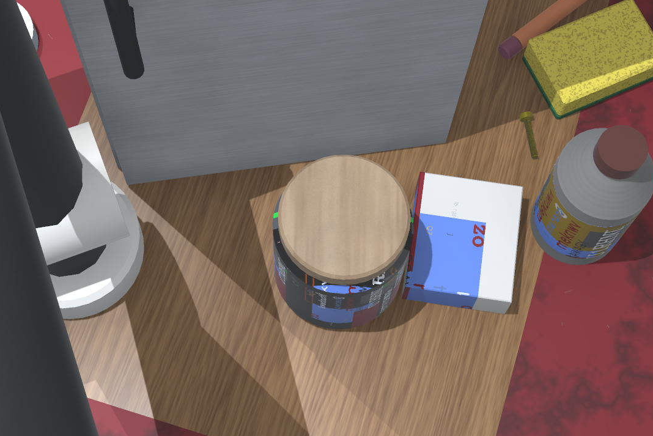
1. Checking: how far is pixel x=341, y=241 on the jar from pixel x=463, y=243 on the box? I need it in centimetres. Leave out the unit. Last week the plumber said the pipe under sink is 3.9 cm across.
12
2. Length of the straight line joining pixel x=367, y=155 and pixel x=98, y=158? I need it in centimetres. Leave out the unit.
22.4
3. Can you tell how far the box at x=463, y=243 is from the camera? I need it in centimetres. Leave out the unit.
83.4
